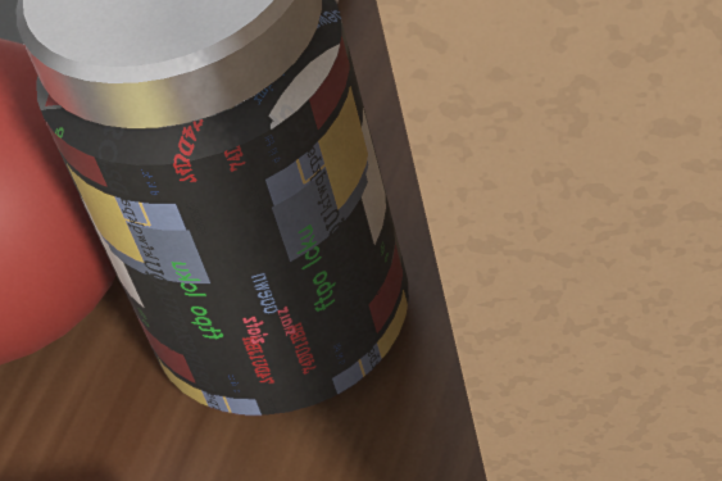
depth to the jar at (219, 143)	27.4 centimeters.
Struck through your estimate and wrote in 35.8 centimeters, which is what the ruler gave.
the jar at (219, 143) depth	35.8 centimeters.
